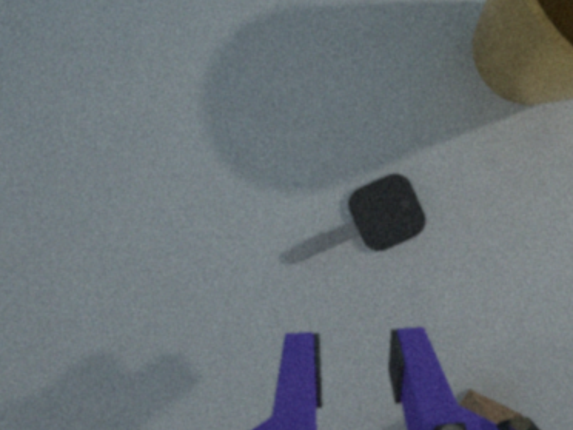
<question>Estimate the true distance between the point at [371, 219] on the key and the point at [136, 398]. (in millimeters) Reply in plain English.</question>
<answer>The point at [371, 219] on the key and the point at [136, 398] are 137 millimetres apart.</answer>
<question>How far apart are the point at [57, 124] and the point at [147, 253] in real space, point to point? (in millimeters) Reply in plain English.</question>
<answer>The segment joining the point at [57, 124] and the point at [147, 253] has a length of 76 millimetres.</answer>
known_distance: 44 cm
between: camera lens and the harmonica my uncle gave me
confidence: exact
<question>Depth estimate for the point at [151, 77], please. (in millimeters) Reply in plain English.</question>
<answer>The z-distance from the camera to the point at [151, 77] is 209 millimetres.</answer>
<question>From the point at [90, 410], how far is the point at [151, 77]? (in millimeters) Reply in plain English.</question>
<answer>Going straight from the point at [90, 410] to the point at [151, 77] covers 162 millimetres.</answer>
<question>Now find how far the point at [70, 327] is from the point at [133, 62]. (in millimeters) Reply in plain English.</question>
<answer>From the point at [133, 62] to the point at [70, 327] it is 127 millimetres.</answer>
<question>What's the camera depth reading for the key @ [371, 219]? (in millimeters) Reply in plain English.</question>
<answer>The camera depth at the key @ [371, 219] is 196 millimetres.</answer>
